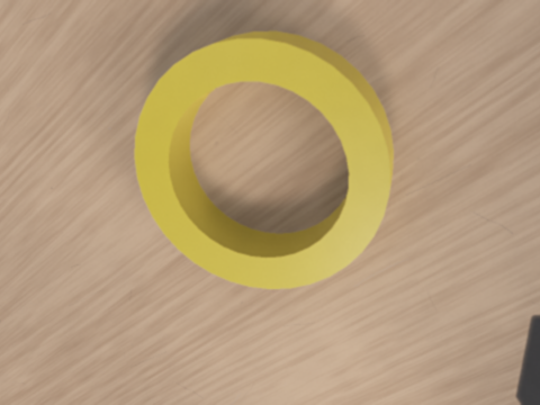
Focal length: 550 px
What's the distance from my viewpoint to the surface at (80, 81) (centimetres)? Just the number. 25.5
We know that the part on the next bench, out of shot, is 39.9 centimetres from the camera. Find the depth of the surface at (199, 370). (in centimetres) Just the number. 30.7
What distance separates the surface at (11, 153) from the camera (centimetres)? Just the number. 28.1
